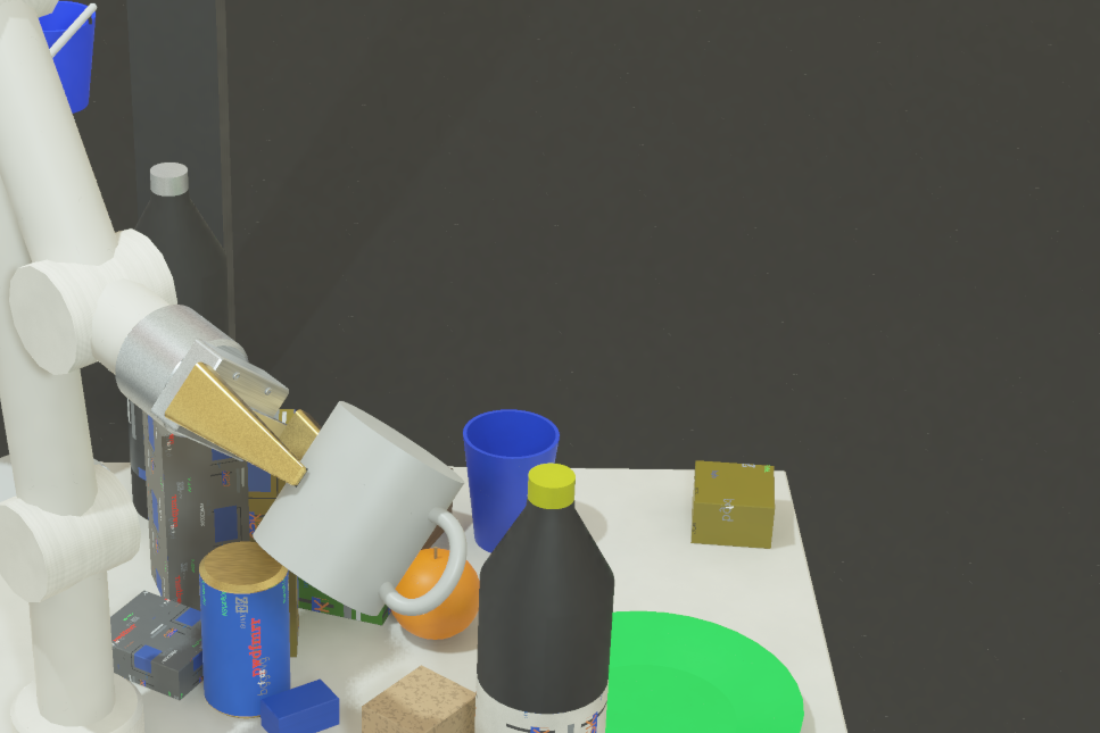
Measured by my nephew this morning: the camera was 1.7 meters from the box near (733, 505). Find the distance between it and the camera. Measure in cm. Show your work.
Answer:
Distance from the camera = 170.0 cm (from the question)
Answer: 170.0 cm
